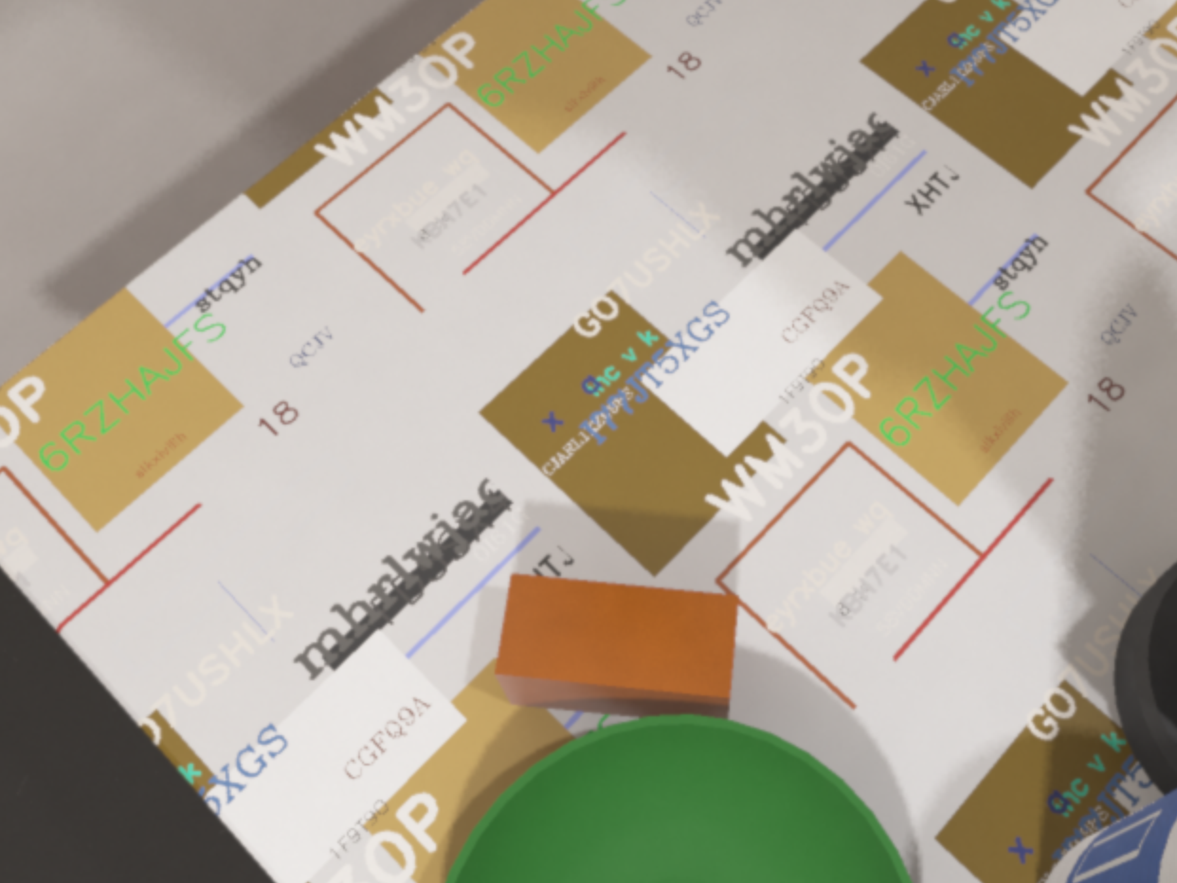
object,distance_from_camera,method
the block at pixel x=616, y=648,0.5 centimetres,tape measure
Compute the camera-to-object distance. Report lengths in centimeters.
It looks closer to 49 centimetres, so I'd double-check that 0.5 centimetres.
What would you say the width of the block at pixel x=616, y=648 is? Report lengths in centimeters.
Around 4.6 centimetres across.
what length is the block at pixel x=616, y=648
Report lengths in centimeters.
Estimated 7.7 centimetres.
